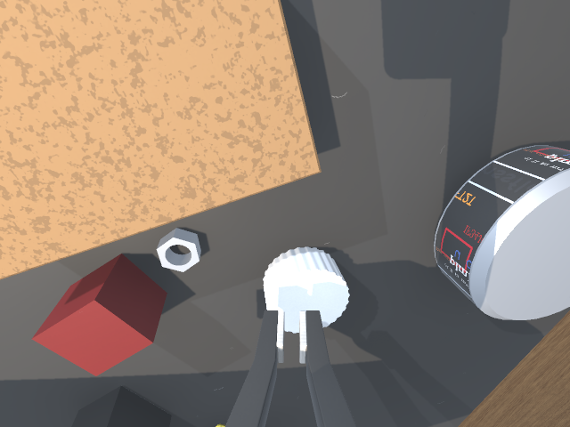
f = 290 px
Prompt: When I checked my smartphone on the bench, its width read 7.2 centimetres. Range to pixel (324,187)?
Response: Relative to the camera, pixel (324,187) sits at a depth of 13.3 centimetres.

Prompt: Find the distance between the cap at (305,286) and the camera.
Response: The camera depth at the cap at (305,286) is 13.4 centimetres.

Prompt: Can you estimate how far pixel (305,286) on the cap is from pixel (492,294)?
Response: A straight line from pixel (305,286) on the cap to pixel (492,294) would be 8.5 centimetres long.

